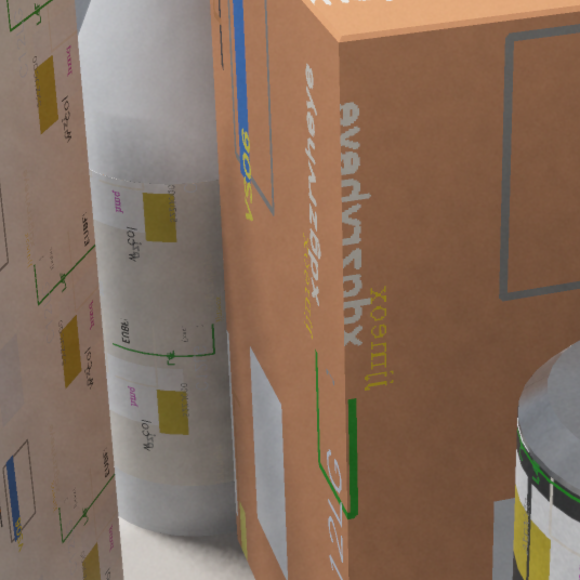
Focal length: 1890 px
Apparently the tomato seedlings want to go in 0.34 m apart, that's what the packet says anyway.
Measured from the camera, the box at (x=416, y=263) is 0.331 m away.
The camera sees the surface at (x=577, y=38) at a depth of 0.319 m.
